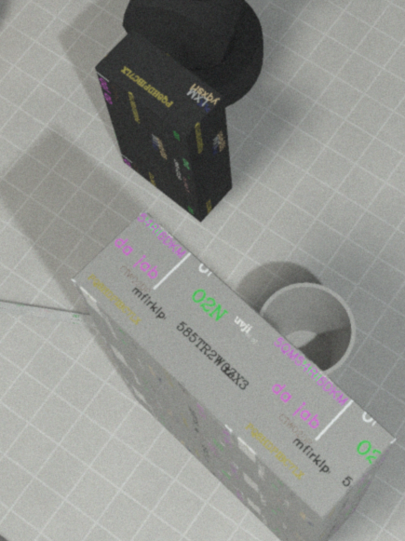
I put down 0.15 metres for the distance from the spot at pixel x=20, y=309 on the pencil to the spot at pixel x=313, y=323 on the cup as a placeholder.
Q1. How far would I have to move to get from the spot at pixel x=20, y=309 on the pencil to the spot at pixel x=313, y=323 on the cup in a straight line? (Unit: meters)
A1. The distance is about 0.229 metres.

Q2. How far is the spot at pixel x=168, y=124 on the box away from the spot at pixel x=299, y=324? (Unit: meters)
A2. roughly 0.197 metres

